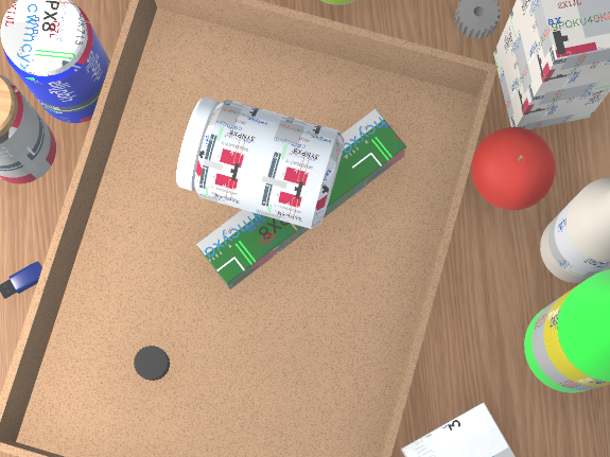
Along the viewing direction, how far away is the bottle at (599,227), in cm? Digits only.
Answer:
92
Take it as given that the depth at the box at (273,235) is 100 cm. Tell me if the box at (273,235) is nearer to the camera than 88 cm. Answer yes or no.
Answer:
No.
